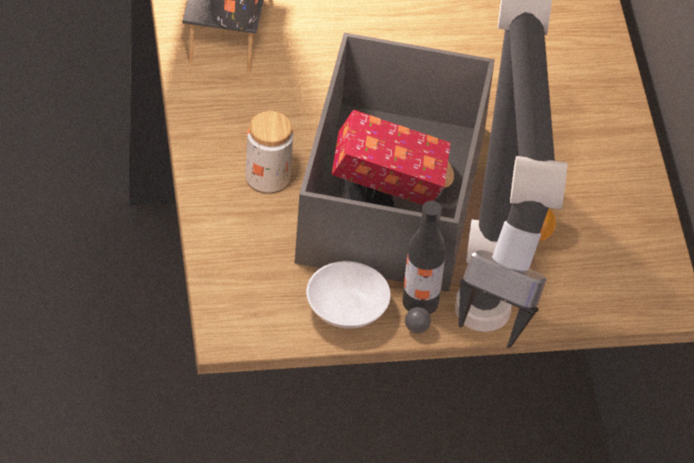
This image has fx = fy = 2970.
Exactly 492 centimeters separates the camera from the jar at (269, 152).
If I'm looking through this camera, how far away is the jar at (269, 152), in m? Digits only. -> 4.92
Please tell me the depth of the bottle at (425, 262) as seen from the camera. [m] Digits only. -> 4.74
